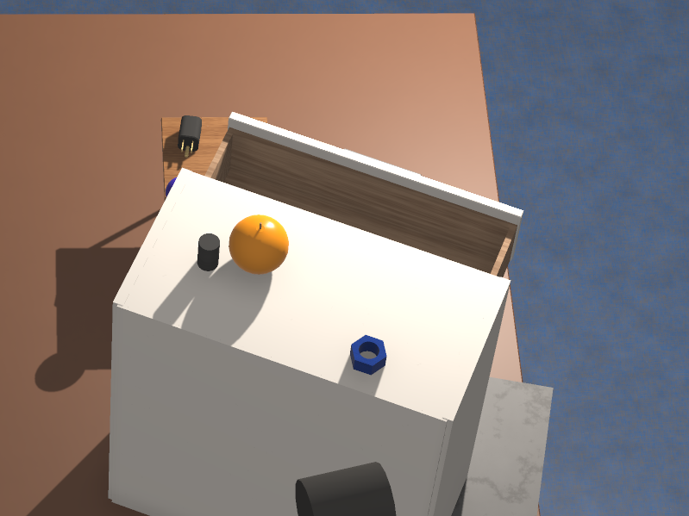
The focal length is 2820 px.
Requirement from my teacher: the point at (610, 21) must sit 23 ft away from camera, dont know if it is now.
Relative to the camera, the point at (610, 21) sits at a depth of 17.9 ft.
